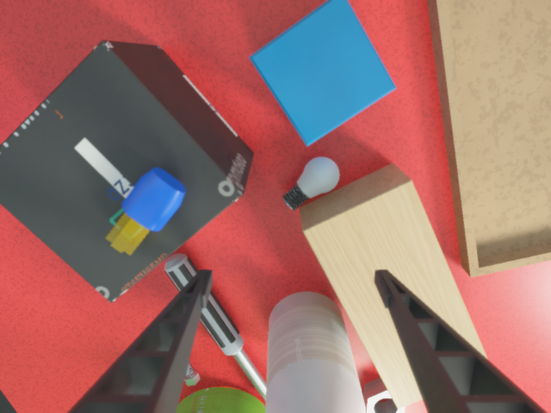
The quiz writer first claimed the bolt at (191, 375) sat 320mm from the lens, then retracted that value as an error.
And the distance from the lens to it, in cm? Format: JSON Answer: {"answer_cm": 28.9}
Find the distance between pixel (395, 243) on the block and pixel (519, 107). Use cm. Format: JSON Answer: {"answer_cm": 10.2}
